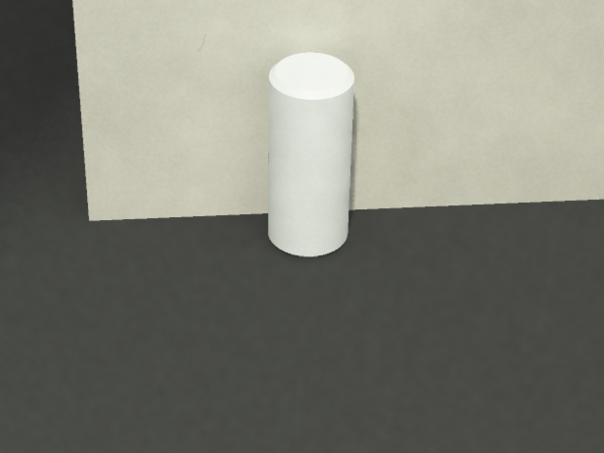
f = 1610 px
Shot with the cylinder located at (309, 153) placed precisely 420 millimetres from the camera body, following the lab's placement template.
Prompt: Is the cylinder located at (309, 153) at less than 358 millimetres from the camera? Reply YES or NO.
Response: NO.

